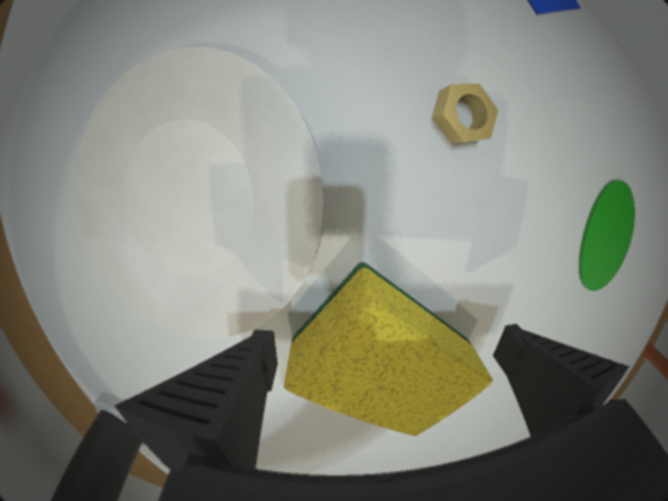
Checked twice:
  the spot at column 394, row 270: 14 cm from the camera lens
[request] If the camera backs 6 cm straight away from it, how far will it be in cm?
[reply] 20
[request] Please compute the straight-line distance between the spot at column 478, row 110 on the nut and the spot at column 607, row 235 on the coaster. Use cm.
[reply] 17.1
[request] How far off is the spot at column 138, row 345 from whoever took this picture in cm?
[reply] 16.5
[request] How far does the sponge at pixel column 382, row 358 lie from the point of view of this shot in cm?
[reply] 10.8
